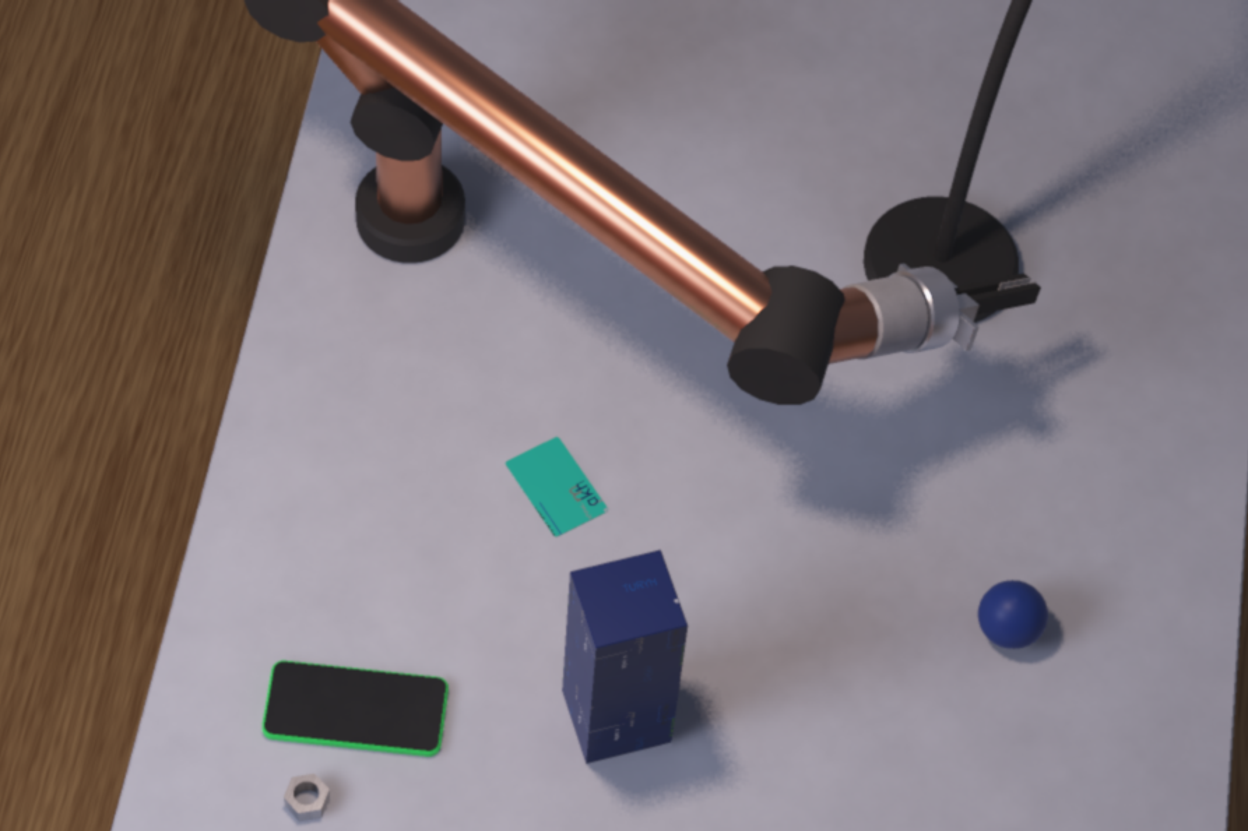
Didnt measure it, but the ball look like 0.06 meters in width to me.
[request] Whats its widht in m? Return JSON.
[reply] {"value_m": 0.05}
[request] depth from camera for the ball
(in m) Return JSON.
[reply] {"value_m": 2.39}
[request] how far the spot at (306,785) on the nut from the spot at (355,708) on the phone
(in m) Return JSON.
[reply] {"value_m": 0.08}
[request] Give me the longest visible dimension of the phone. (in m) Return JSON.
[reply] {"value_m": 0.15}
